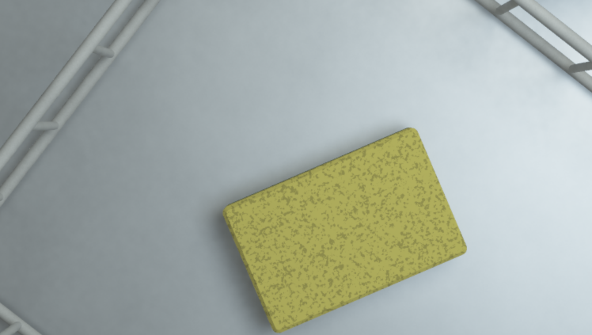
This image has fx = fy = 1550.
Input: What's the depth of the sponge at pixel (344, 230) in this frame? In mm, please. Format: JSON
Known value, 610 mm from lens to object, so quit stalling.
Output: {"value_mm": 610}
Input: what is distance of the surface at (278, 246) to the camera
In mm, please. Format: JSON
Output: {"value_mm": 610}
